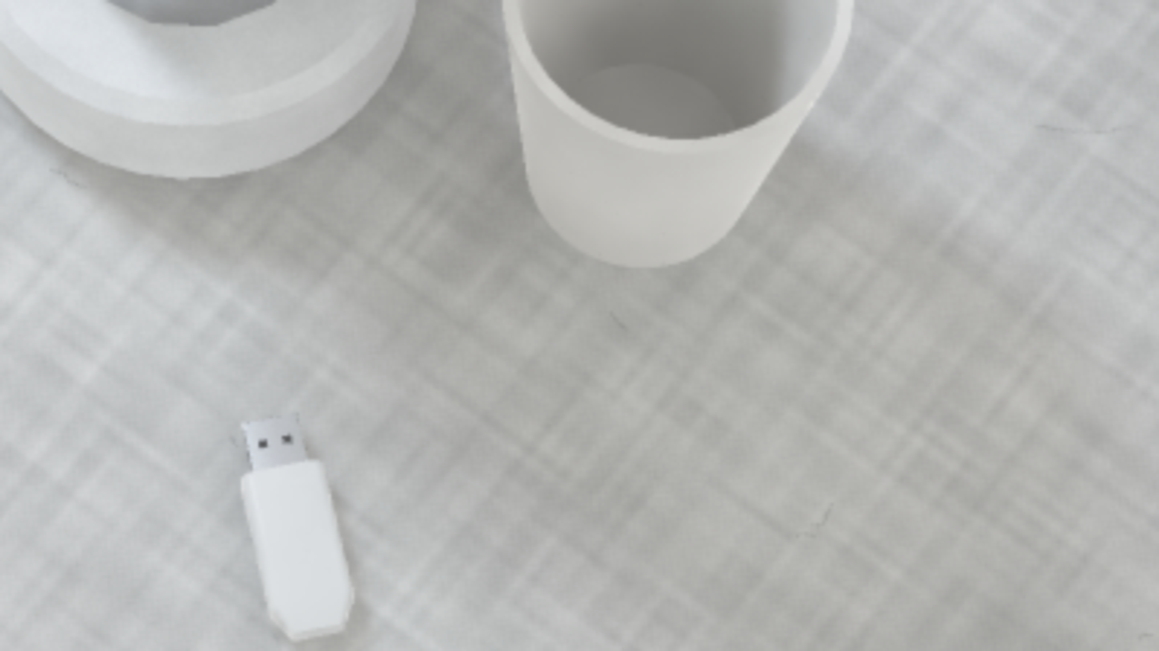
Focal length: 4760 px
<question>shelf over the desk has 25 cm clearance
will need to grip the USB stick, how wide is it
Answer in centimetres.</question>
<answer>~1.8 cm.</answer>
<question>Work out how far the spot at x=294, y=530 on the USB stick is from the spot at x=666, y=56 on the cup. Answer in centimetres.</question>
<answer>~13.7 cm.</answer>
